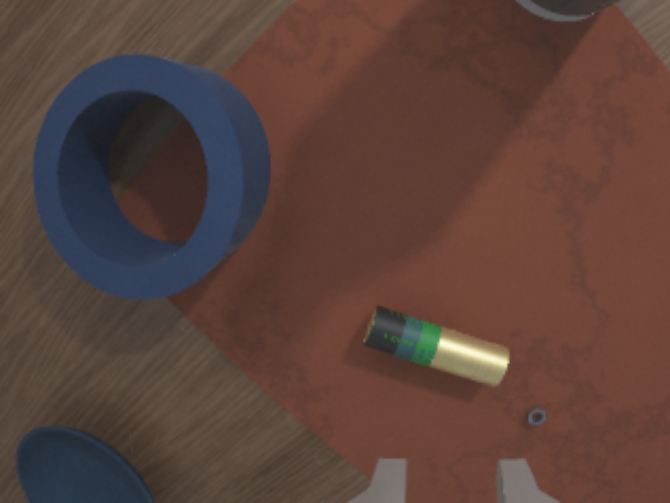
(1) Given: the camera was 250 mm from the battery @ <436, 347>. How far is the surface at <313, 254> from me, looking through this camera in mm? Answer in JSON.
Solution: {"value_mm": 267}
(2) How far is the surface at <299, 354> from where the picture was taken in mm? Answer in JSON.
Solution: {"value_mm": 281}
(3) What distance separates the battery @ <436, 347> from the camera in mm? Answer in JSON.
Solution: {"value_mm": 250}
